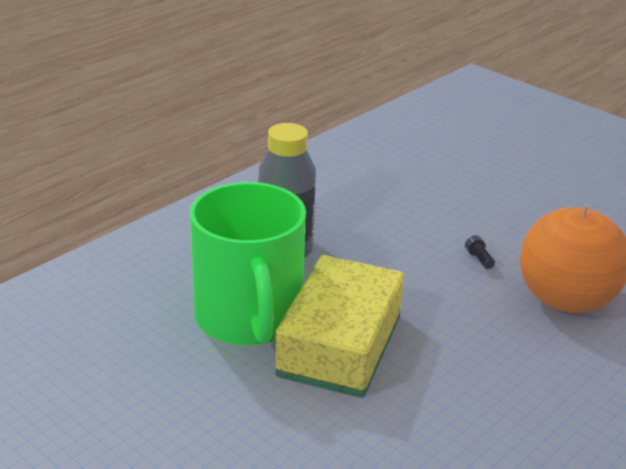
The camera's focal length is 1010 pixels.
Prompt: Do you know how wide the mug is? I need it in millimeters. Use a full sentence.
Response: The physical width of the mug comes out to 78 mm.

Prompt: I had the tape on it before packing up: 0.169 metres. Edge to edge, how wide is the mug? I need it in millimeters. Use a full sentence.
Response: In reality, the mug is 169 mm wide.

